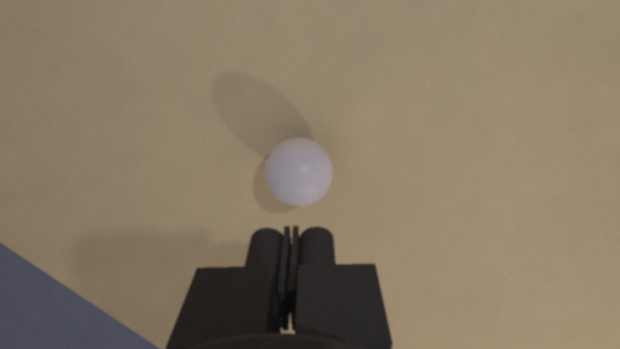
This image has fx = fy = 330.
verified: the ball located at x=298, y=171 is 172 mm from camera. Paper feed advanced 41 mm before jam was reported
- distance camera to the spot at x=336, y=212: 234 mm
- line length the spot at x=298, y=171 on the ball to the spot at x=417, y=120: 79 mm
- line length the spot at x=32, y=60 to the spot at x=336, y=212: 201 mm
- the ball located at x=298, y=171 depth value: 172 mm
